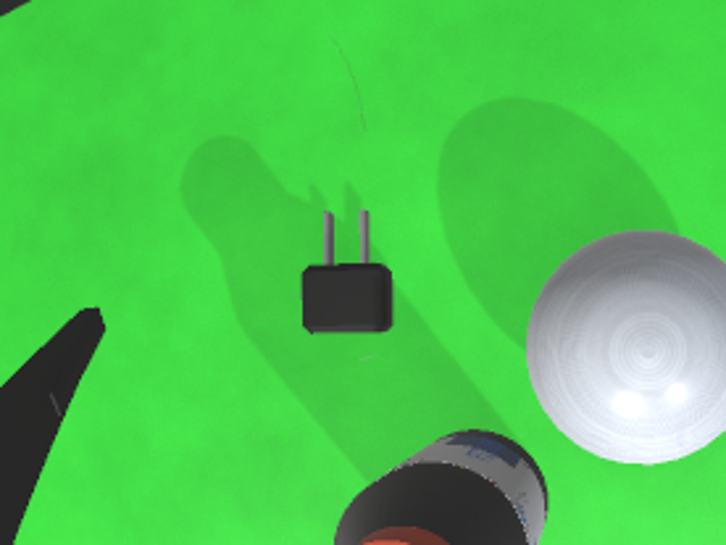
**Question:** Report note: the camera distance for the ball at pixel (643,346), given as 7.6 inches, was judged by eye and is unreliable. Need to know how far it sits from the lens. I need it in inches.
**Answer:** 7.7

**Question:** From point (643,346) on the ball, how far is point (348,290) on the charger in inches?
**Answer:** 4.1

